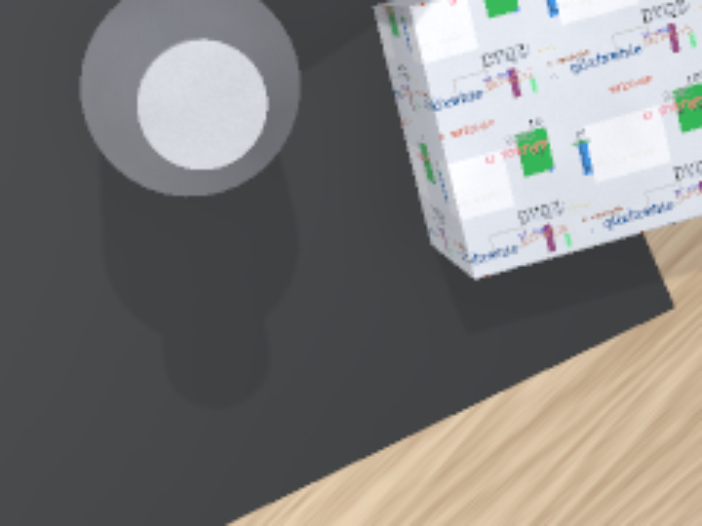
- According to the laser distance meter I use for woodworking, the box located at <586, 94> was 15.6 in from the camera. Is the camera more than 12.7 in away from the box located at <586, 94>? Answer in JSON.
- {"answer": true}
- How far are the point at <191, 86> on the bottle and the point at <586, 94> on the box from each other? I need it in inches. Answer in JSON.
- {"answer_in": 7.3}
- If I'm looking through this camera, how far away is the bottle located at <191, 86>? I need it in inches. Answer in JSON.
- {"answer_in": 9.9}
